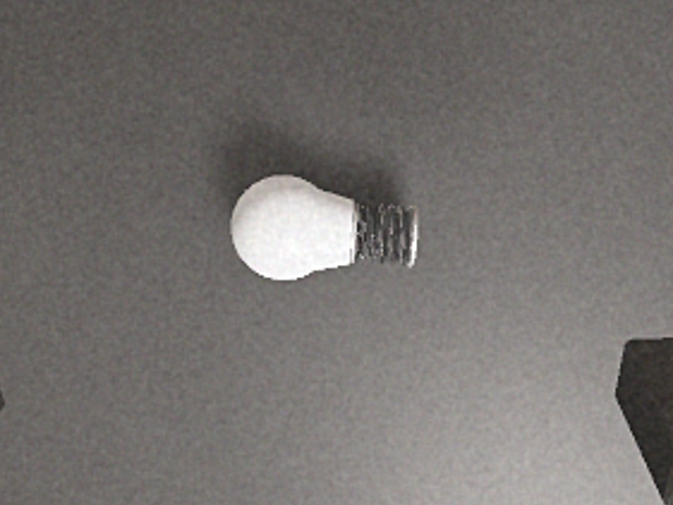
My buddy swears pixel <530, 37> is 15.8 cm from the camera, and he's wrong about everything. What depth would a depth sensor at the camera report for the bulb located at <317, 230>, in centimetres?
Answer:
~15.4 cm.
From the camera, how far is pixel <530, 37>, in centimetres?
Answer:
~16.8 cm.
